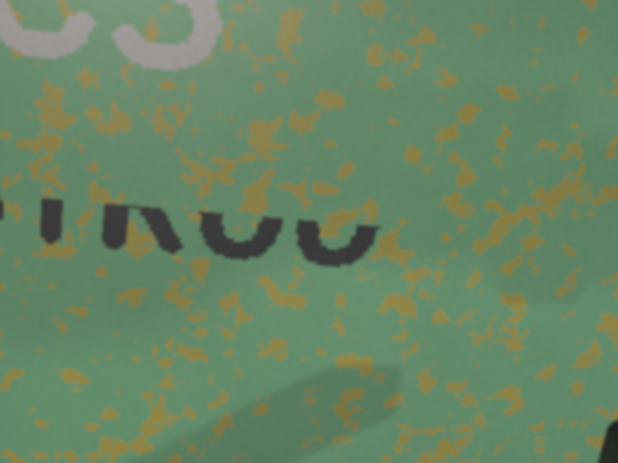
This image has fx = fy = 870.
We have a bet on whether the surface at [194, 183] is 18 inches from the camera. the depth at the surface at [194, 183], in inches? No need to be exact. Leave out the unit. 5
